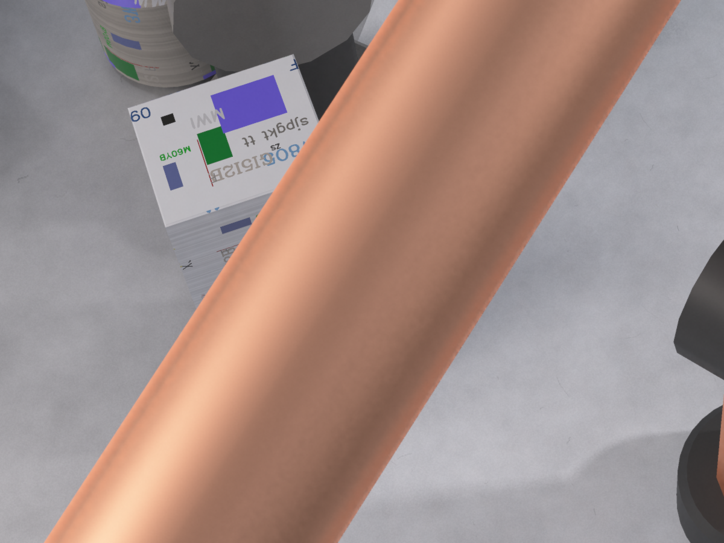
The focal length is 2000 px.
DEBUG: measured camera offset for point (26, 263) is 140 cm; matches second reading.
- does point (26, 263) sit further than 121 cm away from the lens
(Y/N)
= Y
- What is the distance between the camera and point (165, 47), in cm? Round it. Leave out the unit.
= 141
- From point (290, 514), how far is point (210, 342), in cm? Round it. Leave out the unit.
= 5
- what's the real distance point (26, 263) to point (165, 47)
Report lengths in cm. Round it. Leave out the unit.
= 18
